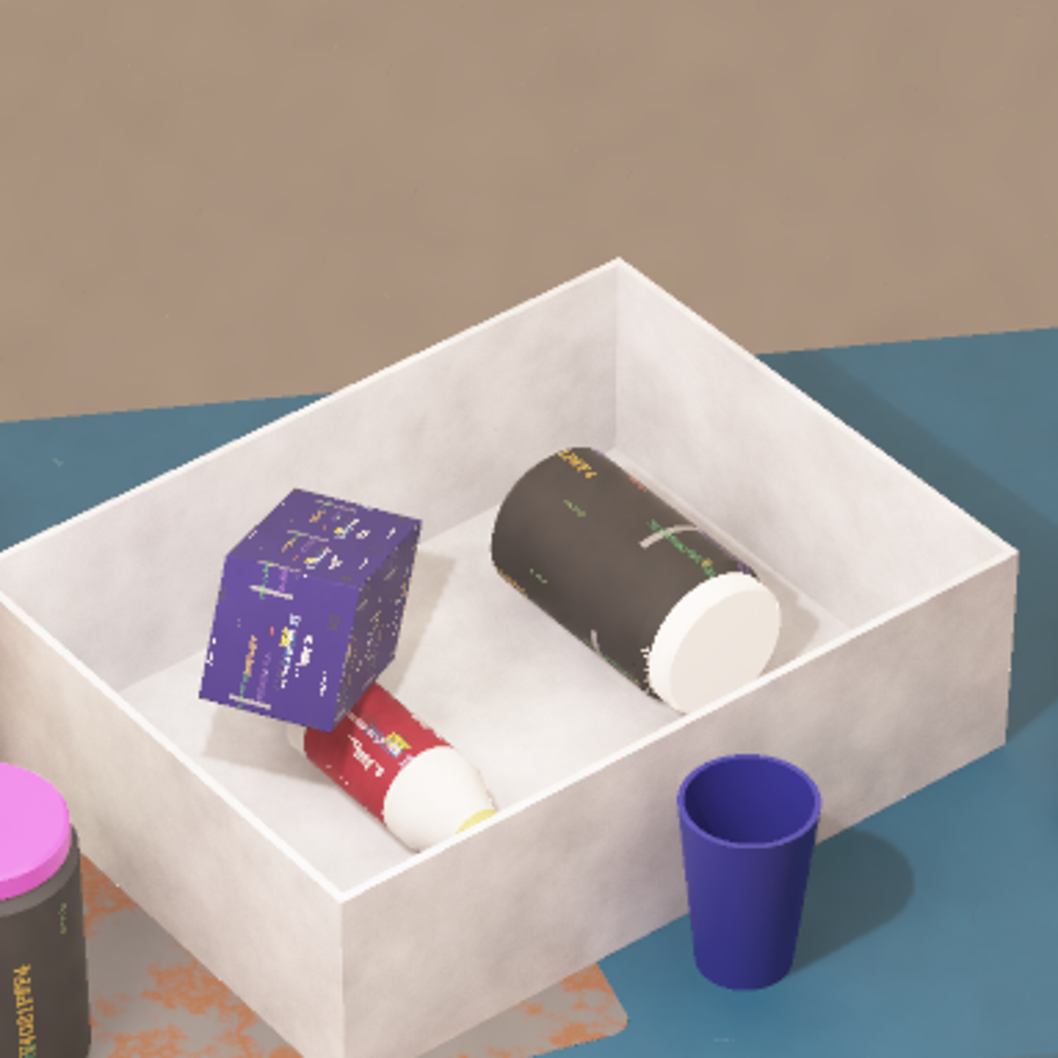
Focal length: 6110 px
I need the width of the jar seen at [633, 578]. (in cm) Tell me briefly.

Somewhere near 8cm.

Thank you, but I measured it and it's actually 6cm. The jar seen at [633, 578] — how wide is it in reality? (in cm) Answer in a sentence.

No need to estimate: it's 6cm.

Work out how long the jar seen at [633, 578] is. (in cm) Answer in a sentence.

It's 12cm long.

